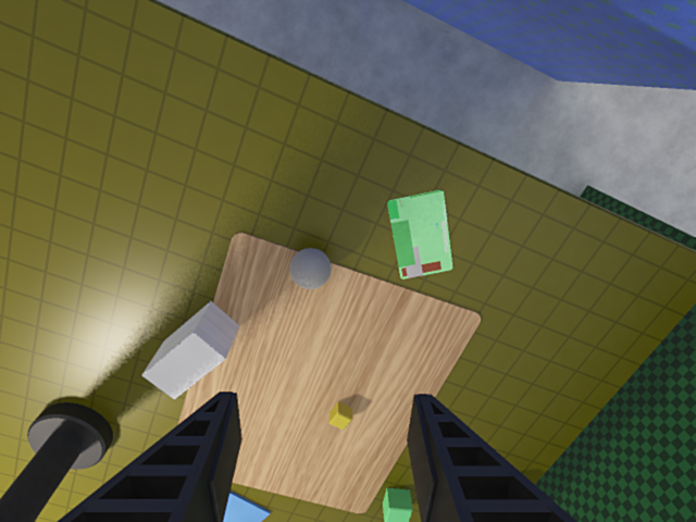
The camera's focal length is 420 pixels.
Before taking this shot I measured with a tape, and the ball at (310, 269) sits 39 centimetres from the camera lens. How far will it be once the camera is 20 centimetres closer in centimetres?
That comes to 19 centimetres.
